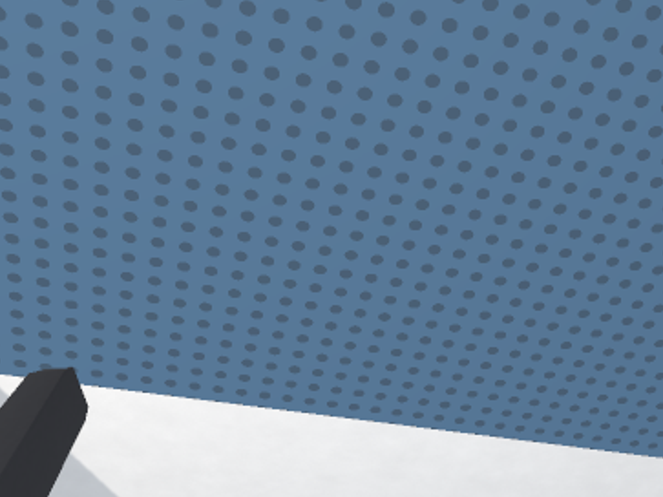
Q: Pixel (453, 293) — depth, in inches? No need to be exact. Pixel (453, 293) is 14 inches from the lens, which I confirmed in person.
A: 14 inches
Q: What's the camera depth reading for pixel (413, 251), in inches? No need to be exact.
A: 13 inches
